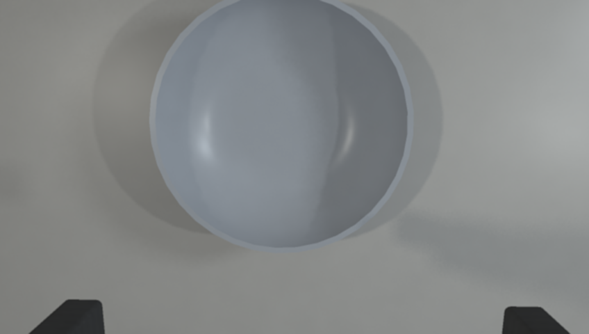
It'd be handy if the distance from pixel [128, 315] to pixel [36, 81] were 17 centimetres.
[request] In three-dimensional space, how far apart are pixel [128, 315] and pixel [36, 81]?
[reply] Approx. 15.4 centimetres.
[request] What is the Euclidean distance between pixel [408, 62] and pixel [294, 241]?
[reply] Approx. 12.1 centimetres.
